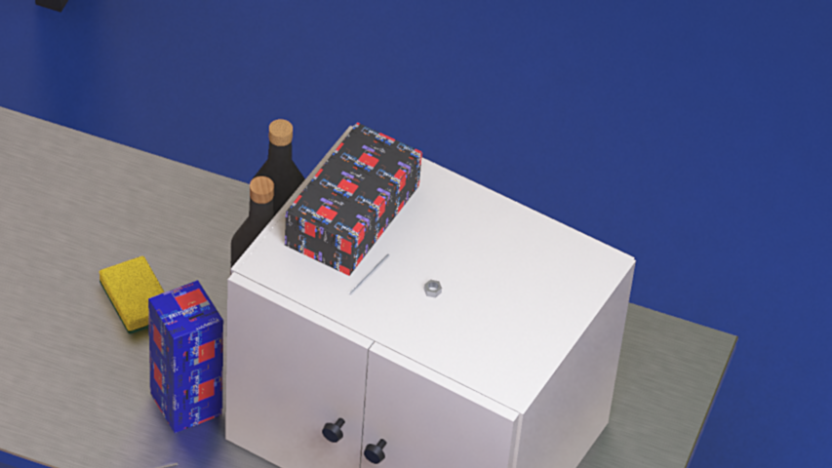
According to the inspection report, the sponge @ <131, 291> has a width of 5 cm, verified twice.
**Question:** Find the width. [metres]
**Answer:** 0.05 m.

